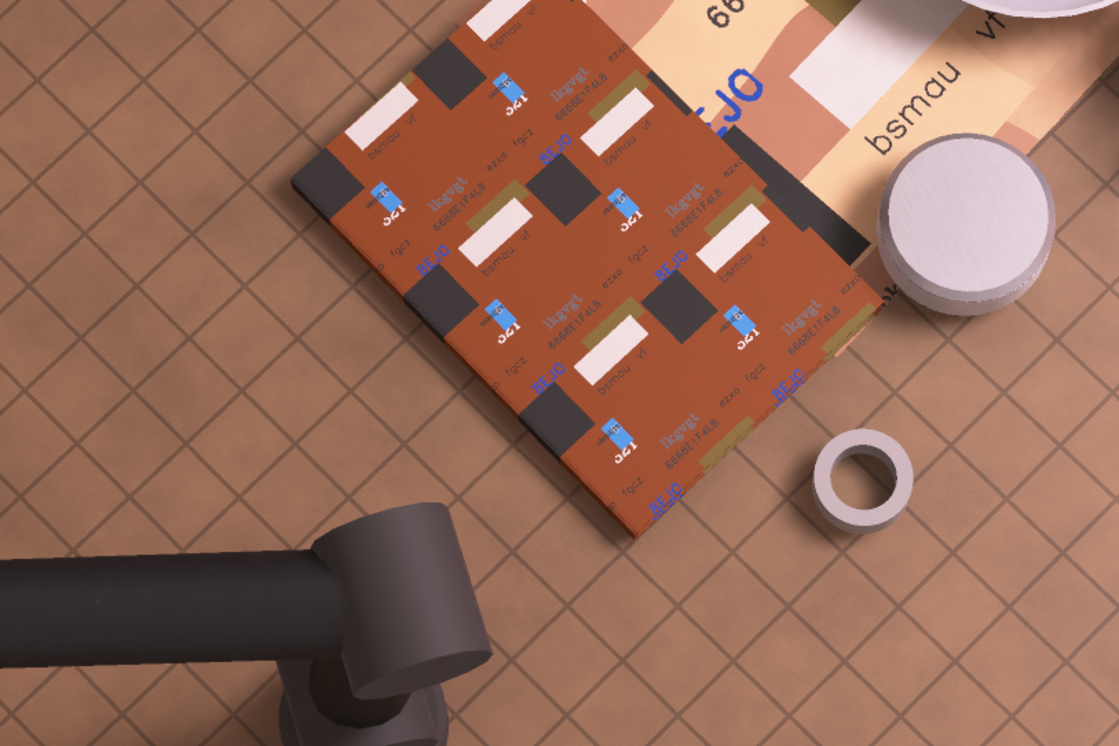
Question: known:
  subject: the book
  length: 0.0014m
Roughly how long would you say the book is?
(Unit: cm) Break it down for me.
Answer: 0.0014m can't be right, so I'll go by the picture.
Depth ≈ 204.8 cm
Opposite edges: (416, 67), (760, 422)
Apparent size = √((760 − 416)² + (422 − 67)²) = 494 px
Focal length ≈ 4220 px
True size = depth × apparent size ÷ focal length = 204.8 × 494 ÷ 4220 = 24.0 cm
